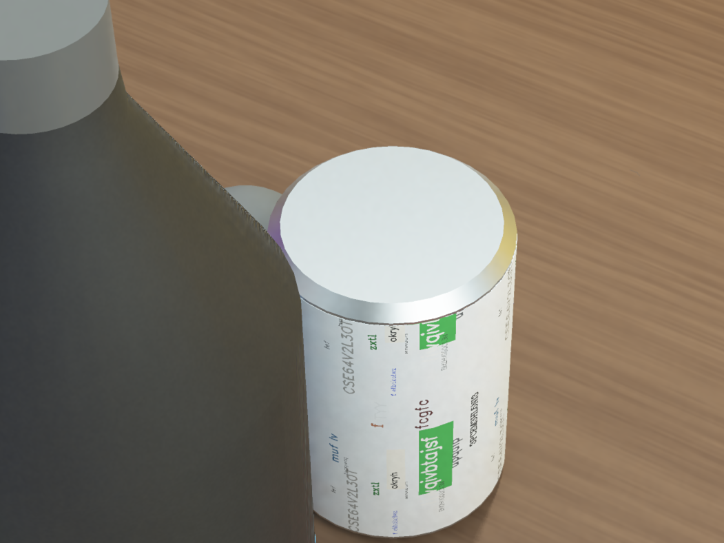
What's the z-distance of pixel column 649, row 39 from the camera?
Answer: approximately 799 millimetres
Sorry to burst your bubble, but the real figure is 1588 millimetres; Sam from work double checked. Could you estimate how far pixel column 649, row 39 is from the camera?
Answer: 1588 millimetres
